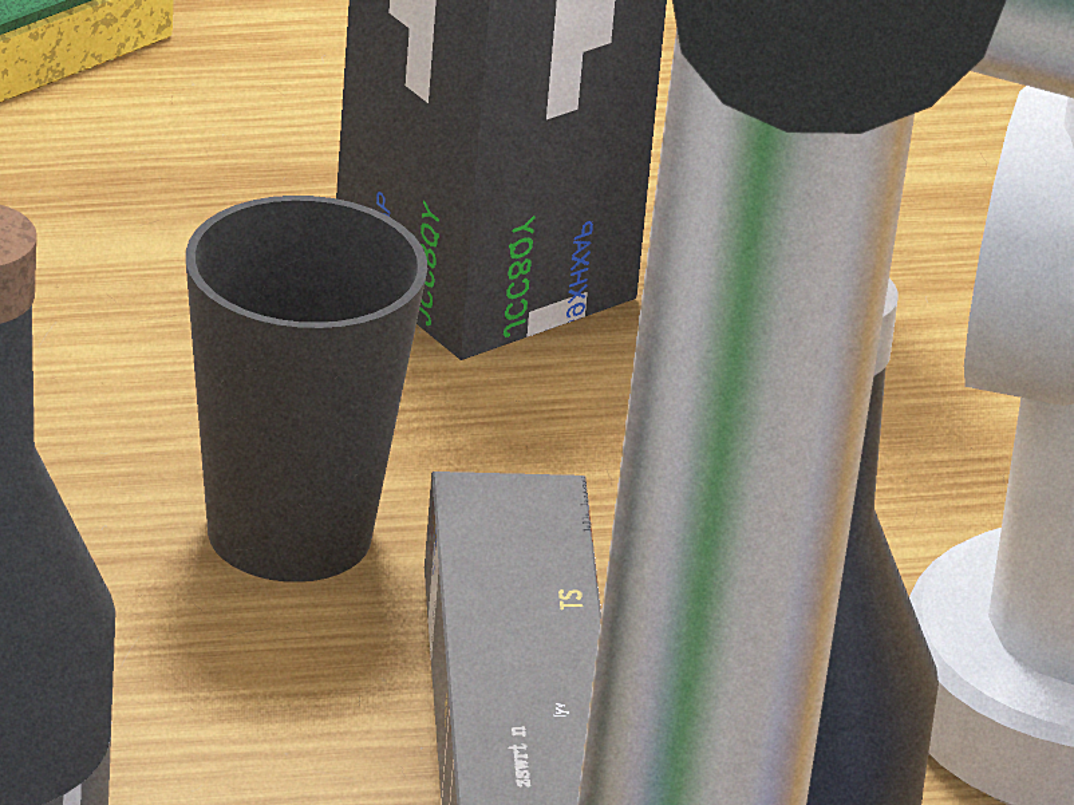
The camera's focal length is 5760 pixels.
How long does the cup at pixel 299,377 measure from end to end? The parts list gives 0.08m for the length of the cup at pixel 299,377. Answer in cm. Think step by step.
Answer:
Actual size ≈ 8.0 cm (your figure)
Answer: 8.0 cm
